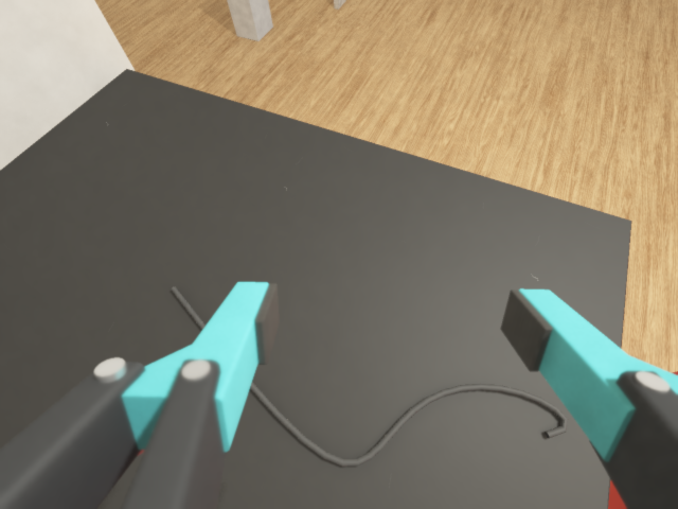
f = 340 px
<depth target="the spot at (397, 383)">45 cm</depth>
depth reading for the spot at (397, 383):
45 cm
